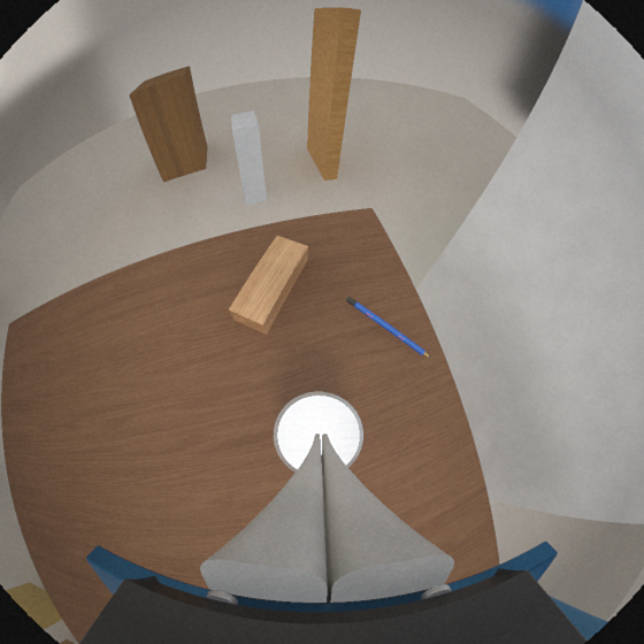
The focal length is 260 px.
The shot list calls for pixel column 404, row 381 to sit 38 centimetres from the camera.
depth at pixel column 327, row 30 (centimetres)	71.8
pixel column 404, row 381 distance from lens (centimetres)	32.5
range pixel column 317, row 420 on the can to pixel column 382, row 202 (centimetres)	163.9
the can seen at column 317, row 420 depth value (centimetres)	19.7
